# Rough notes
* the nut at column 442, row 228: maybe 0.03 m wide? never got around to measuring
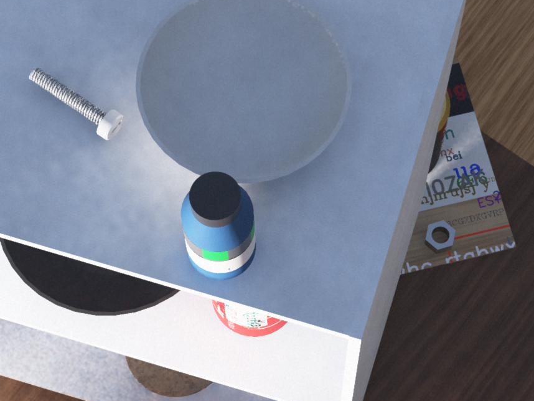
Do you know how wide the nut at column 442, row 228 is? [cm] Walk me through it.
Depth ≈ 151.3 cm
Edges: (426, 234), (453, 239)
Span in pixels = √((453 − 426)² + (239 − 234)²) = 27 px
Focal length ≈ 1640 px
Physical span = depth × span in pixels ÷ focal length = 151.3 × 27 ÷ 1640 = 2.5 cm
